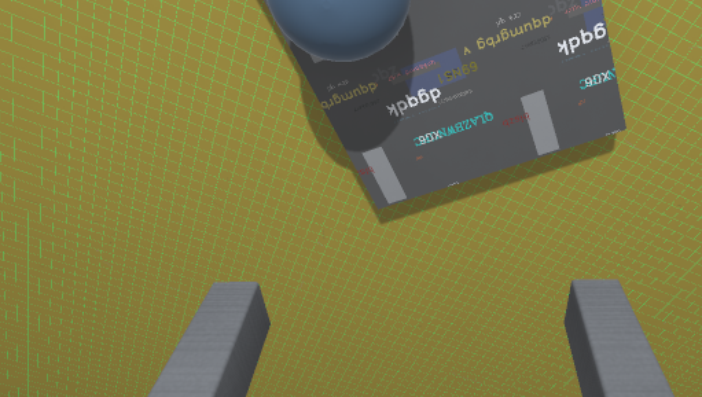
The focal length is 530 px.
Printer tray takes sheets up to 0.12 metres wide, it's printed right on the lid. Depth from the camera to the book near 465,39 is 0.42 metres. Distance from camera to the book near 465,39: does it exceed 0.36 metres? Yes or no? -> yes
